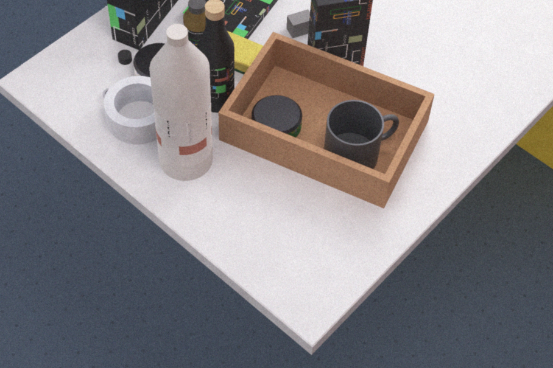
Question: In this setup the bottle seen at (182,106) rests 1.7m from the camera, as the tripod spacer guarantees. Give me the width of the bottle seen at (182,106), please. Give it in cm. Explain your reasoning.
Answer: Depth ≈ 170.0 cm (from the question)
Edge pixels: (152, 104), (210, 100)
Size in the image = √((210 - 152)² + (104 - 100)²) = 58 px
Focal length ≈ 1050 px
Actual size = depth × size in the image / focal length = 170.0 × 58 / 1050 = 9.4 cm
